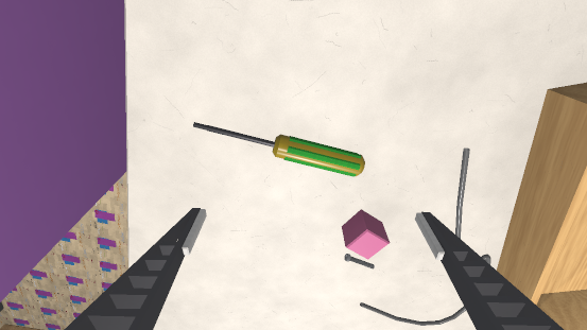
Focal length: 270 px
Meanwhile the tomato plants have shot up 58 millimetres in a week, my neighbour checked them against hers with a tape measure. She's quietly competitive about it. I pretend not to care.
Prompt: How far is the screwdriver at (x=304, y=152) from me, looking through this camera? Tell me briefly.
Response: Approximately 203 millimetres.

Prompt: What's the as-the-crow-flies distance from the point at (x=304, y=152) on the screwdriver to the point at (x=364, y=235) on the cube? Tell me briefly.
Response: approx 94 millimetres

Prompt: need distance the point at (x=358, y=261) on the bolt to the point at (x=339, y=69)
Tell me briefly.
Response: ~200 millimetres

